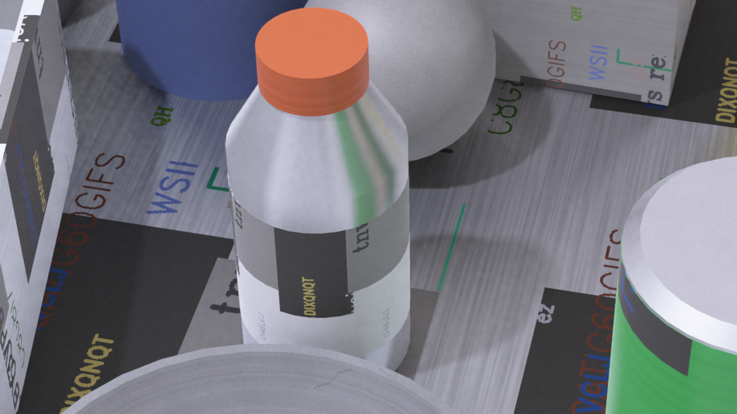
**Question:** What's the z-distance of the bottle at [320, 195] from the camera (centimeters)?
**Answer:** 54.6

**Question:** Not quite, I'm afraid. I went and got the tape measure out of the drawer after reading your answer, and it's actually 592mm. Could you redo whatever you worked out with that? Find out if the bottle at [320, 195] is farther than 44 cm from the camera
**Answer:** Yes.

